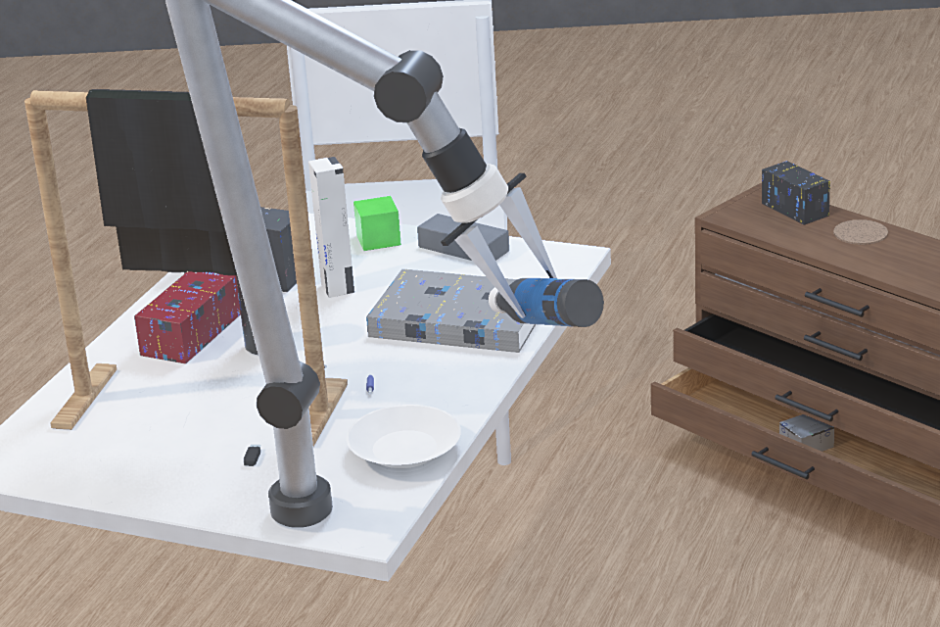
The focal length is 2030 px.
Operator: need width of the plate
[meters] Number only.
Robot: 0.14
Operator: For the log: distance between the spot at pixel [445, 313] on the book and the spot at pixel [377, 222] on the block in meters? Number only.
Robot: 0.3
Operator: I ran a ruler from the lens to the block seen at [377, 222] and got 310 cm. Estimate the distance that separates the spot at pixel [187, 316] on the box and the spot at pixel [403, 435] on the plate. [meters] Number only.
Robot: 0.39
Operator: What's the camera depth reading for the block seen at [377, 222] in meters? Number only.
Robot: 3.1
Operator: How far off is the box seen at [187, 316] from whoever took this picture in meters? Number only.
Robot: 2.82
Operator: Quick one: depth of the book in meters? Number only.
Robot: 2.85
